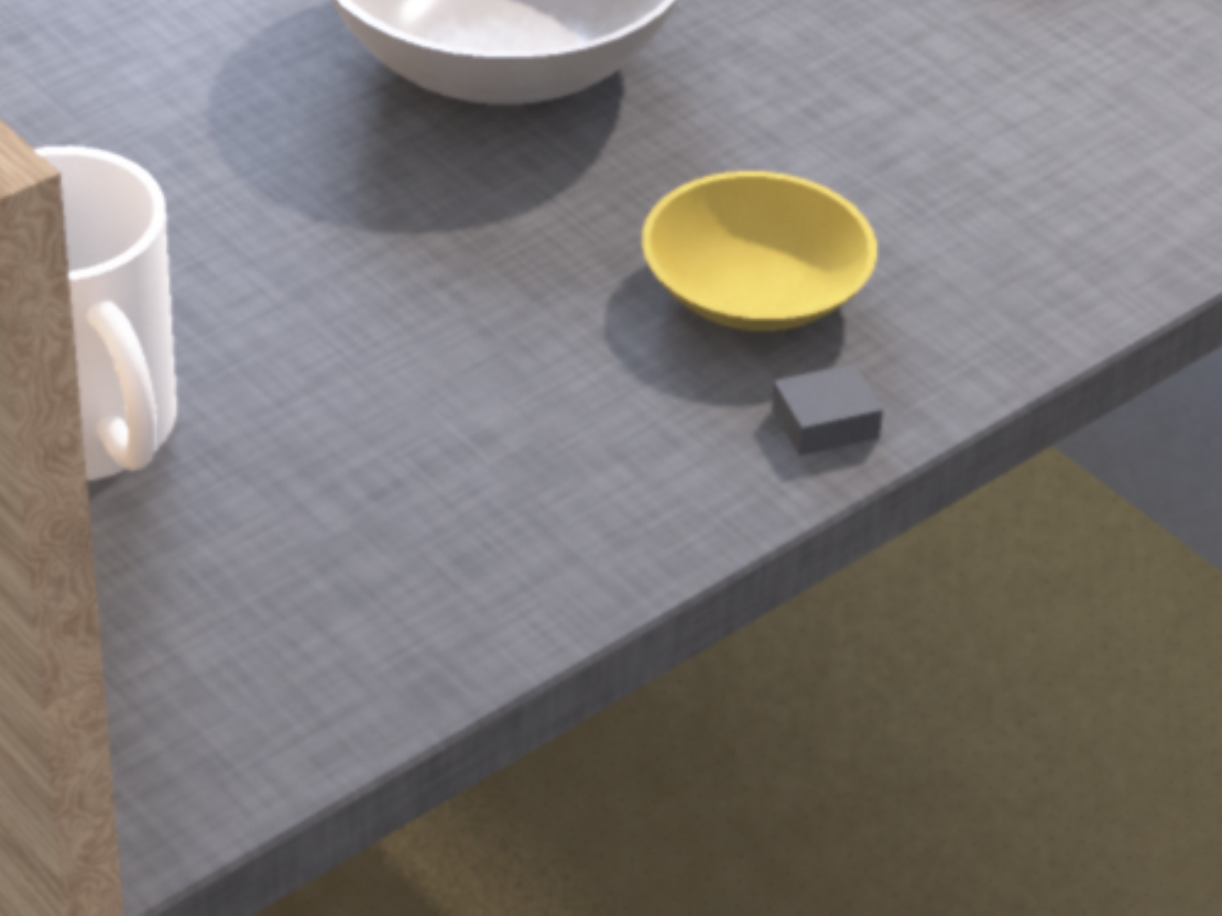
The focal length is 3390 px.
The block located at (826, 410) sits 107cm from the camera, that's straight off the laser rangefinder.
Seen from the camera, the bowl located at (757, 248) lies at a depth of 115cm.
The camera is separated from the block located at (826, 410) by 107cm.
